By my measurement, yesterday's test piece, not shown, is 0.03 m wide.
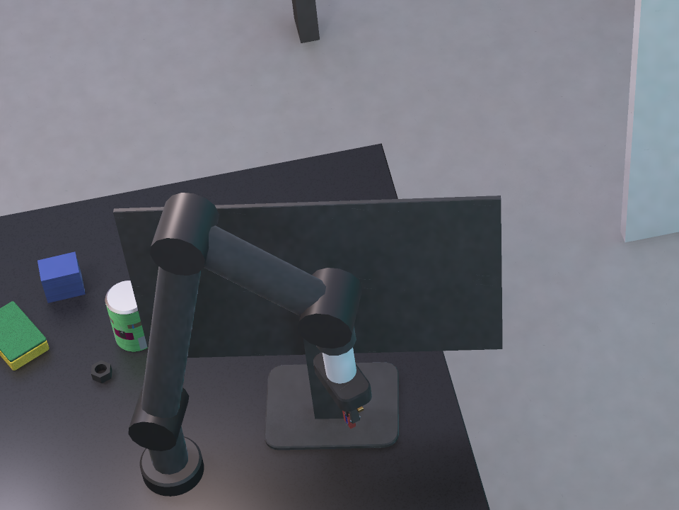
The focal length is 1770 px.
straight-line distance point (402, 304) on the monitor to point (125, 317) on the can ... 0.52 m
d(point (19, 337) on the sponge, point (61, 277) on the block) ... 0.13 m
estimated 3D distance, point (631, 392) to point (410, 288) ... 1.17 m
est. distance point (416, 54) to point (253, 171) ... 1.25 m
